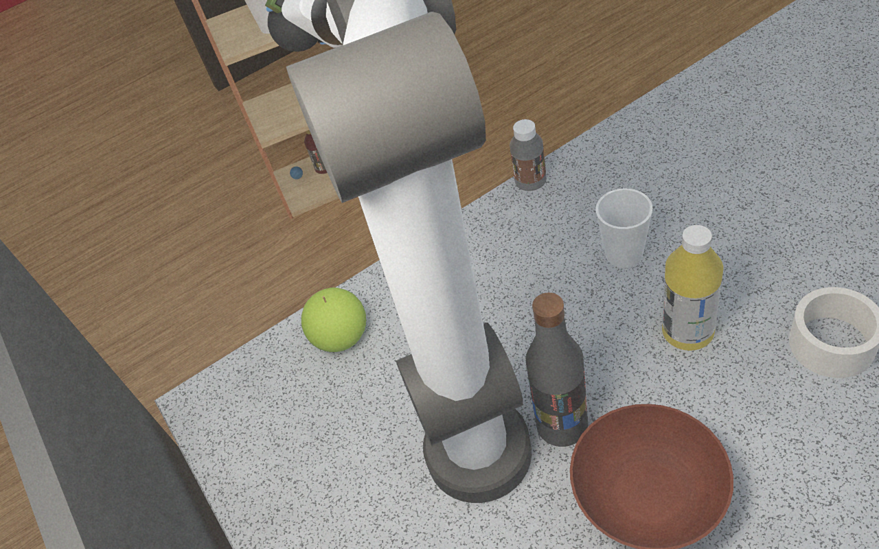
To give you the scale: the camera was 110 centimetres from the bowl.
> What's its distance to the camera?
From what you told me, 110 centimetres.
